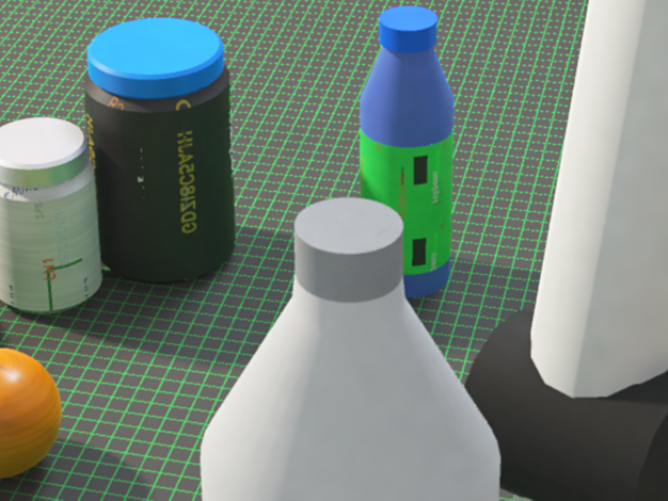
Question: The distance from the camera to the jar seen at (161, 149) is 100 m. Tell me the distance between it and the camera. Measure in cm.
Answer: I think there's been a mix-up: it looks like 104.1 cm, not 100 m.

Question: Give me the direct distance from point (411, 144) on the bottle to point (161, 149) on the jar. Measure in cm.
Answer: 13.3 cm

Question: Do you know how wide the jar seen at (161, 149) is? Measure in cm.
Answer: 7.9 cm

